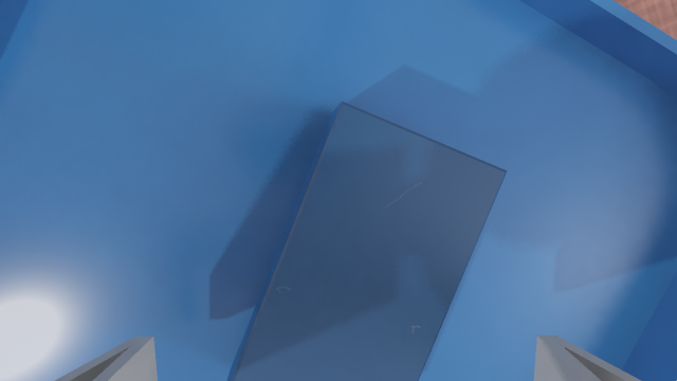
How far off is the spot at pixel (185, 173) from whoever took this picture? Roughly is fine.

5 in

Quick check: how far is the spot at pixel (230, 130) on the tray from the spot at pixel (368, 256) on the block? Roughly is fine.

2 in

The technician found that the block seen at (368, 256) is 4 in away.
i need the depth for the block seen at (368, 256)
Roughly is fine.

4 in

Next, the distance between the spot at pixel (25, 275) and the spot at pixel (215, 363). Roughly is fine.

2 in

